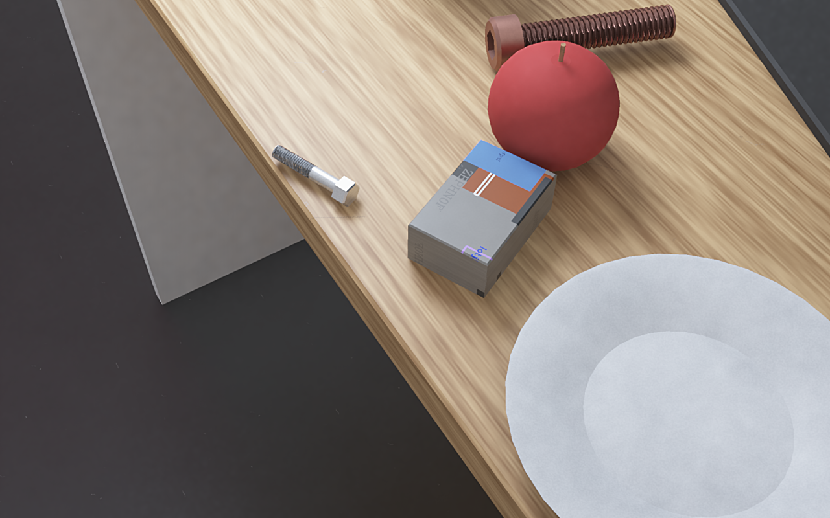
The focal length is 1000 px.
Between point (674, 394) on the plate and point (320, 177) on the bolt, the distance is 21 cm.
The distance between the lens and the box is 48 cm.
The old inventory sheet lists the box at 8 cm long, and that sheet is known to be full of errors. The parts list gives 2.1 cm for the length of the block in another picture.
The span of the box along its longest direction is 7 cm.
